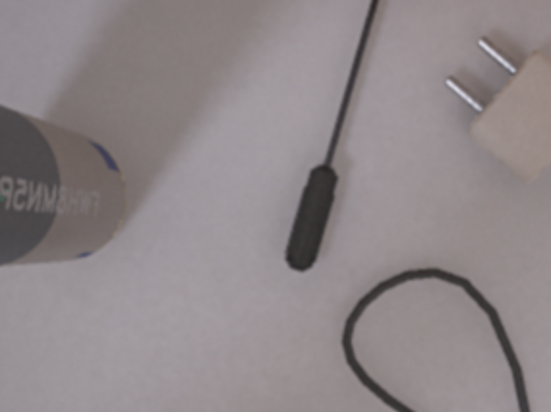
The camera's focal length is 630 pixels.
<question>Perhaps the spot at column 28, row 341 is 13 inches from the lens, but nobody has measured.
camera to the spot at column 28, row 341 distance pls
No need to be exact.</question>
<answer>11 inches.</answer>
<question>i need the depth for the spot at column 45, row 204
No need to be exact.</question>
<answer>8 inches.</answer>
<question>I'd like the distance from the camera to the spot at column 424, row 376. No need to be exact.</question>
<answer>10 inches.</answer>
